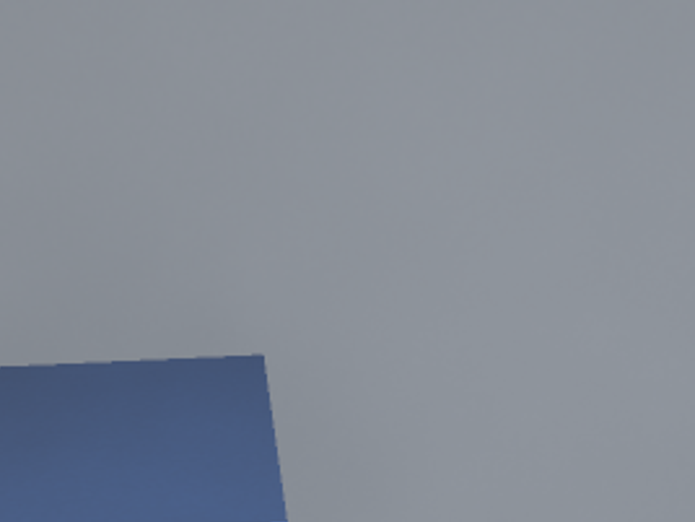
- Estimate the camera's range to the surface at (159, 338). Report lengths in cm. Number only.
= 13
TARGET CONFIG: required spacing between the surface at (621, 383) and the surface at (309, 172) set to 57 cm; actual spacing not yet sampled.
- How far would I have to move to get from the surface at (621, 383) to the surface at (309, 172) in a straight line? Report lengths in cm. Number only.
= 5
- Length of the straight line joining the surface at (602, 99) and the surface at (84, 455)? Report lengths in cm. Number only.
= 7
